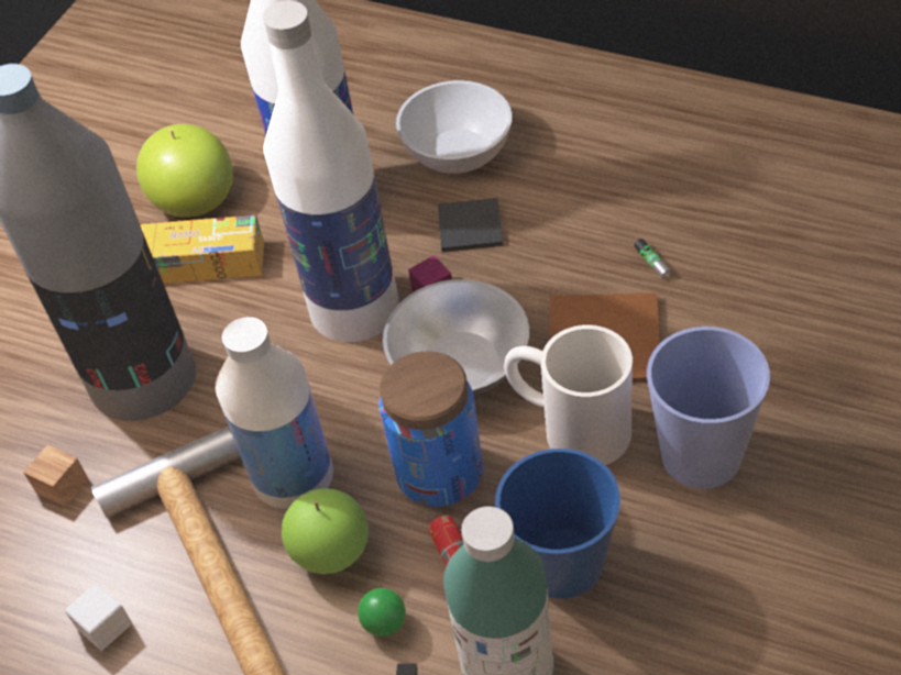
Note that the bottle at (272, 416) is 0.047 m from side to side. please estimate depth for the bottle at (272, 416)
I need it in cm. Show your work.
Actual size ≈ 4.7 cm, as given
Opposite edges: (229, 426), (311, 395)
Size in pixels = √((311 - 229)² + (426 - 395)²) = 88 px
Focal length ≈ 1390 px
Distance = focal length × actual size / size in pixels = 1390 × 4.7 / 88 = 74.2 cm
